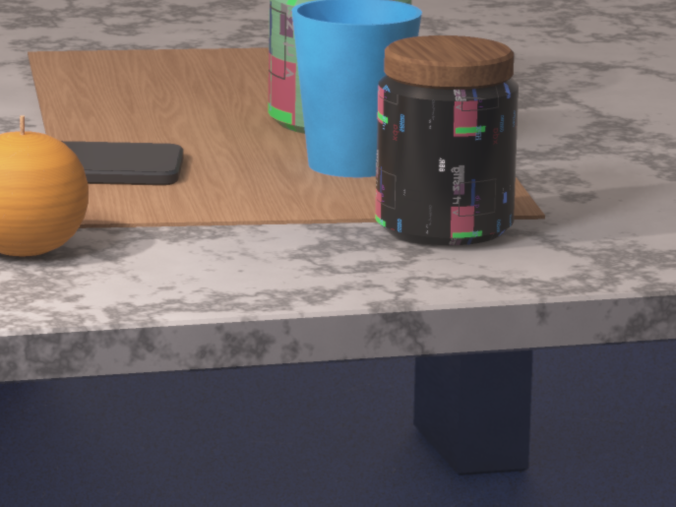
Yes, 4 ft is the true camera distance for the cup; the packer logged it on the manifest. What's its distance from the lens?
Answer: 4 ft
